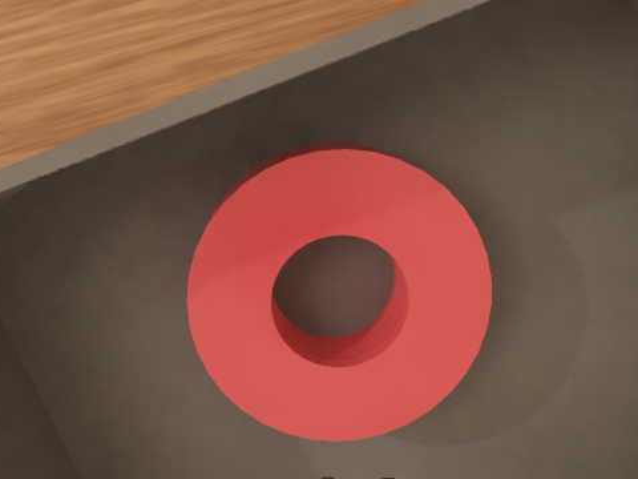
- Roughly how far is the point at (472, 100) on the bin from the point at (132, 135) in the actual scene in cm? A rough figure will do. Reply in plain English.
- Measured point to point, the point at (472, 100) on the bin and the point at (132, 135) are 9 cm apart.
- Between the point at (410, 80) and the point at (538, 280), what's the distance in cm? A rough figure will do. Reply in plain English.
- The distance from the point at (410, 80) to the point at (538, 280) is 6 cm.
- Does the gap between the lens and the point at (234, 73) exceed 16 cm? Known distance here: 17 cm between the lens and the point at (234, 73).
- Yes.
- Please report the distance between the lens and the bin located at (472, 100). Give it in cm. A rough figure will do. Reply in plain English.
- Seen from the camera, the bin located at (472, 100) lies at a depth of 17 cm.
